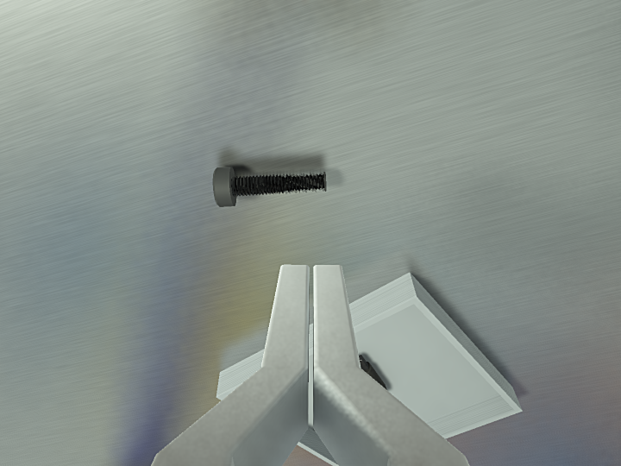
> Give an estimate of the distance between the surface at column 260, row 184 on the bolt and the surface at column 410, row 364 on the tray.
It comes to 19cm.
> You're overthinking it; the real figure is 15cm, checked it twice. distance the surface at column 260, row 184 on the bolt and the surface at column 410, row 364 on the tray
Using the given value, 15cm.
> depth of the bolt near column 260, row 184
17cm.
